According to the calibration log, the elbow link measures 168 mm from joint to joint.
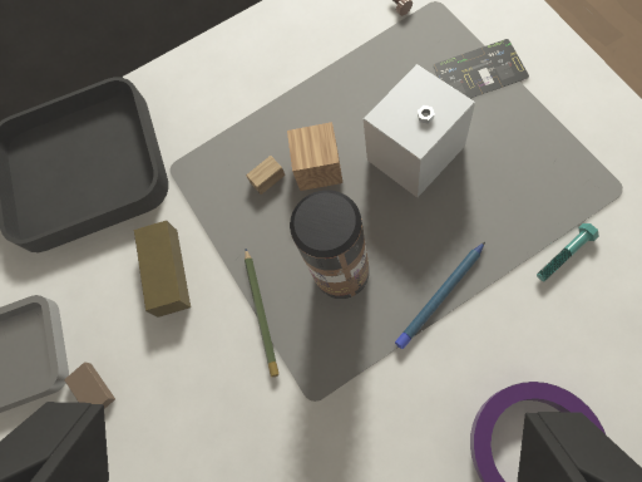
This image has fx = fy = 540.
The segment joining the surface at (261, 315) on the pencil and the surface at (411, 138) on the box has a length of 211 mm.
